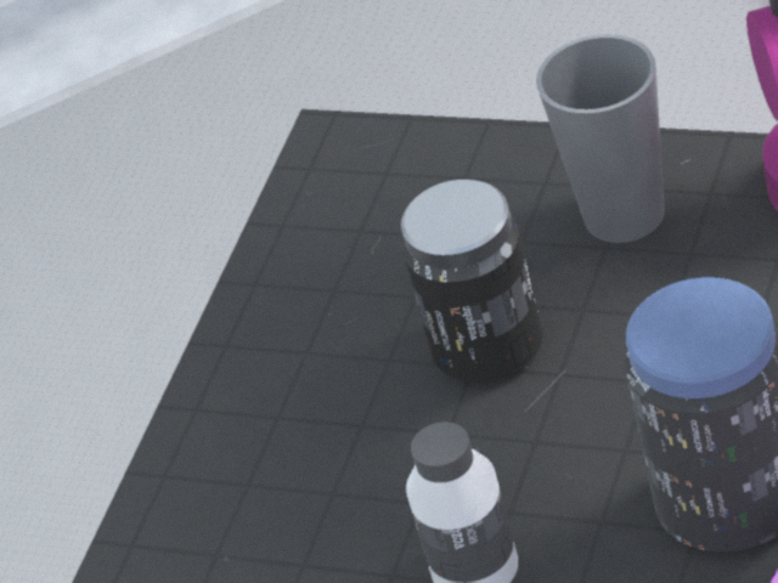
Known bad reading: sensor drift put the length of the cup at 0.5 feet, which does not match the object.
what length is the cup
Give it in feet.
approximately 0.4 feet
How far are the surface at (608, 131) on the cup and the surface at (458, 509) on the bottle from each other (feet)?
approximately 0.9 feet
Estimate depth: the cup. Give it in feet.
approximately 5.2 feet
